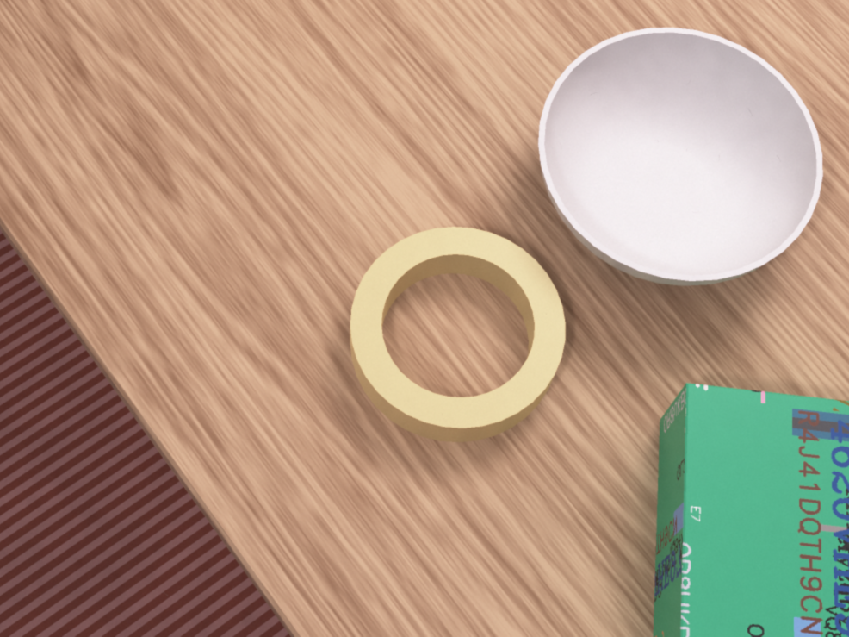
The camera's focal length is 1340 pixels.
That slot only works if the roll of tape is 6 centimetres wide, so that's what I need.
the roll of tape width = 11 centimetres
